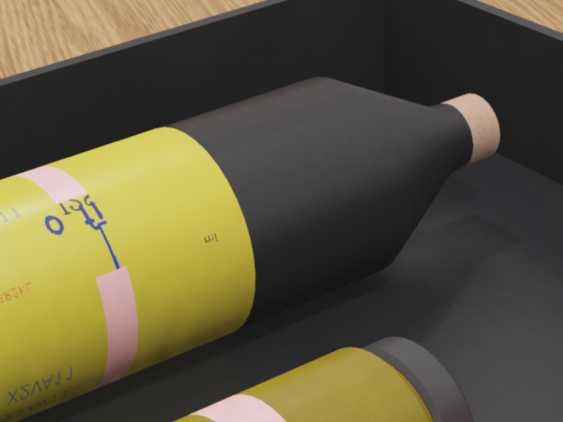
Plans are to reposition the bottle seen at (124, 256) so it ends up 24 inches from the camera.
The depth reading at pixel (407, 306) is 28.2 inches.
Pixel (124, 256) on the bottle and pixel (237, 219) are 2 inches apart.
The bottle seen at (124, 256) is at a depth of 24.6 inches.
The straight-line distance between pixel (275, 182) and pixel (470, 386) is 4.3 inches.
